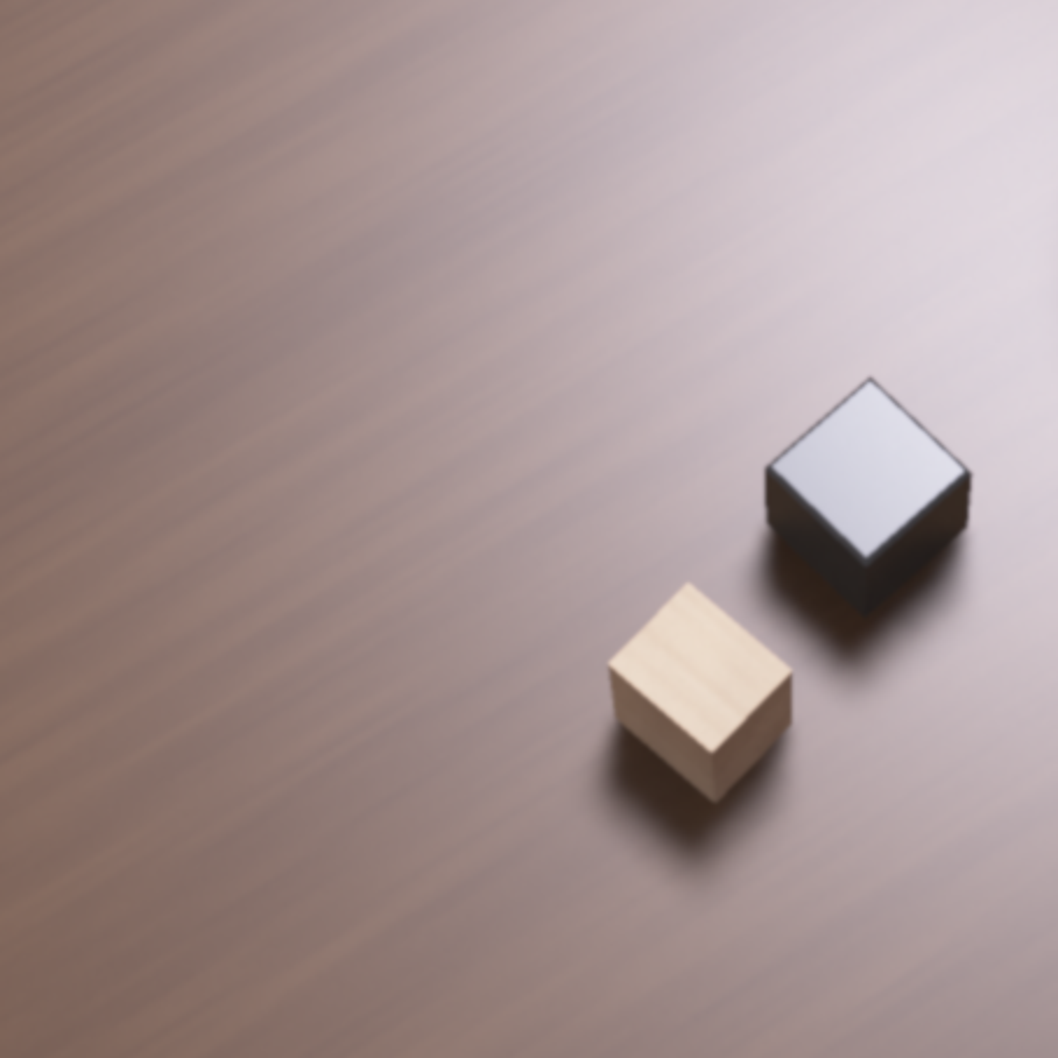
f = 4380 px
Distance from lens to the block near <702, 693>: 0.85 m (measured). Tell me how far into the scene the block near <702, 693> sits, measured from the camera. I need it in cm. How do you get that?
Distance from the camera = 85.0 cm (as stated)
So the depth is 85.0 cm.
